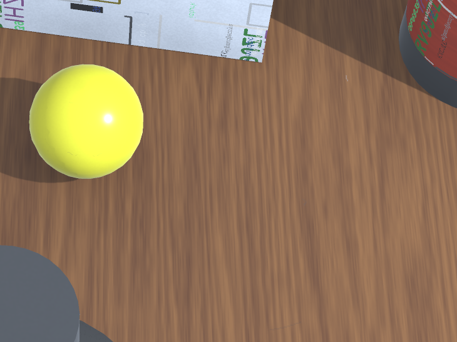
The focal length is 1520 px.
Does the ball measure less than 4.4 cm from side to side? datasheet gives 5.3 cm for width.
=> no
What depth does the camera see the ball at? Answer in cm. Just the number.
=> 69.6
